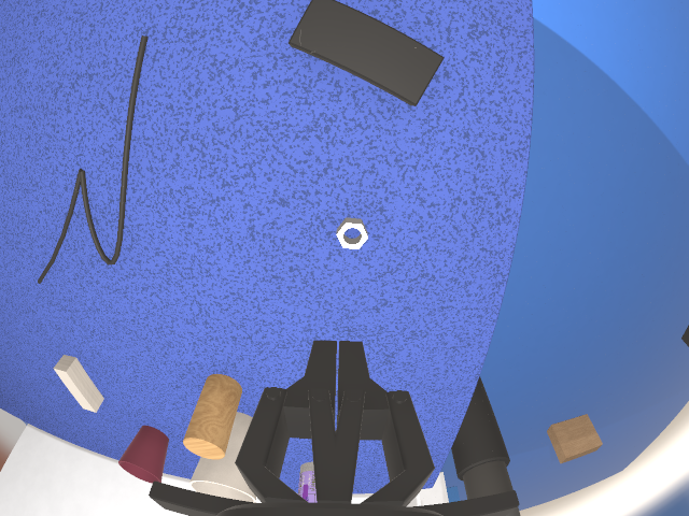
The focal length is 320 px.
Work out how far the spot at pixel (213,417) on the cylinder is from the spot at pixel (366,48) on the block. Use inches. 12.6 inches
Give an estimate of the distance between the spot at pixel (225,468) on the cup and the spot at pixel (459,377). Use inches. 10.4 inches
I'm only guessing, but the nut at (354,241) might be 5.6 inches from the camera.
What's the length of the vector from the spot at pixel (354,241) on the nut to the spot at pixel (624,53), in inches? 55.7 inches
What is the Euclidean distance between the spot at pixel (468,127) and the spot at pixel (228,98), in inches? 6.3 inches
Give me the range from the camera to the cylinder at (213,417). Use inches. 10.3 inches
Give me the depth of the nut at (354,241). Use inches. 9 inches
